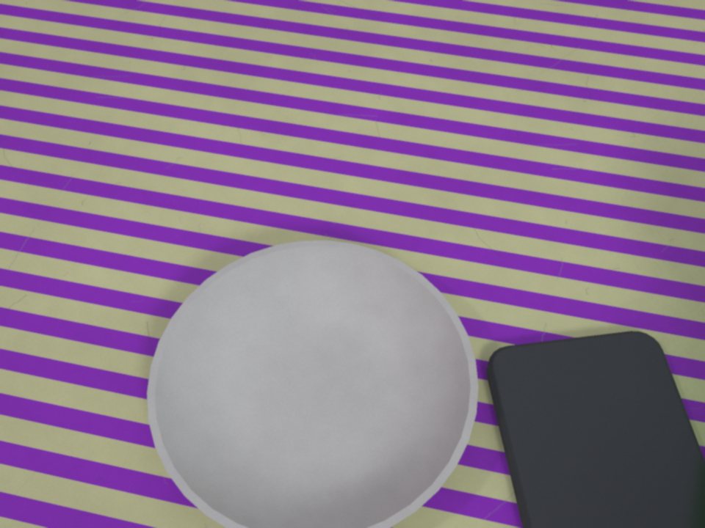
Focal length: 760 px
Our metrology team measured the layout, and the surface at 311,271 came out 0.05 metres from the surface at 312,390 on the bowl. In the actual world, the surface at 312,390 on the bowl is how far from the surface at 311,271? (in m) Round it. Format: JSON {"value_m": 0.05}
